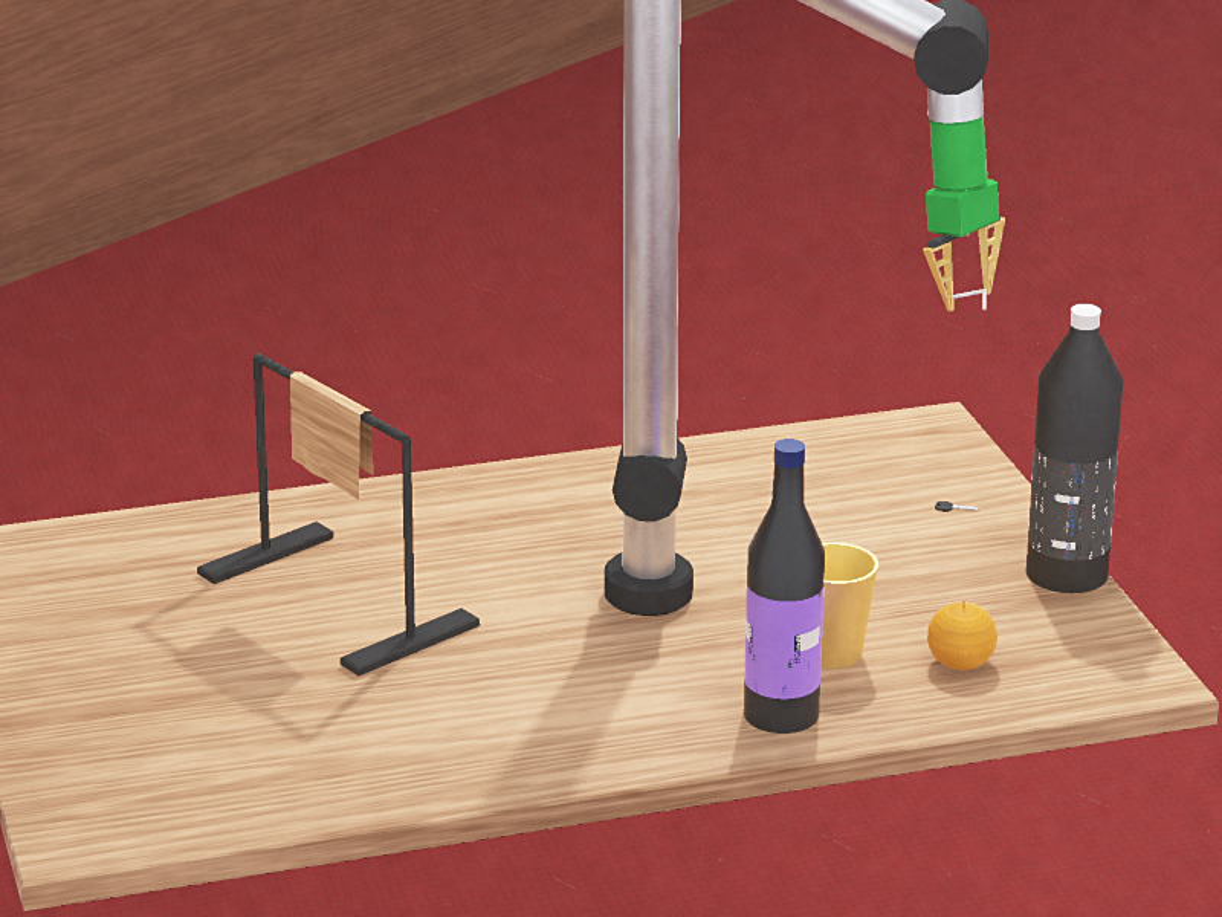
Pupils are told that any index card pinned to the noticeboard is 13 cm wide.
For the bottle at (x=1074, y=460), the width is 9 cm.
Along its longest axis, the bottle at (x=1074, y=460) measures 32 cm.
